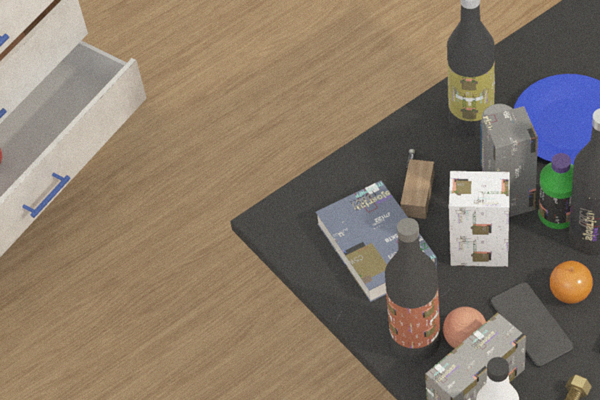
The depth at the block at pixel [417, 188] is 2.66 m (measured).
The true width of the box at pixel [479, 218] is 0.09 m.
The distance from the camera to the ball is 2.48 m.
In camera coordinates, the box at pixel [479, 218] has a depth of 2.51 m.
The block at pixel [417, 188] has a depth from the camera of 2.66 m.
